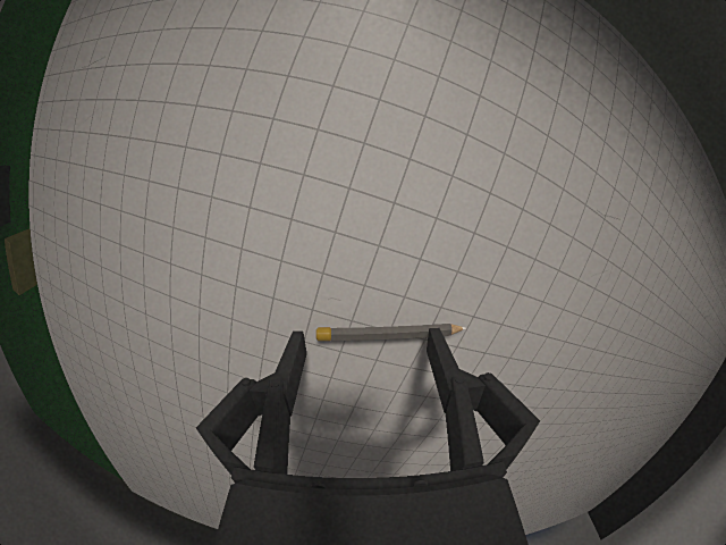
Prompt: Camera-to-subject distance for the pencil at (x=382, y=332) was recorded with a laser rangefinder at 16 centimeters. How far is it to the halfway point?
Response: 8 centimeters.

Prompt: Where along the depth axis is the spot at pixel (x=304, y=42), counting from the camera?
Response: 10.7 centimeters.

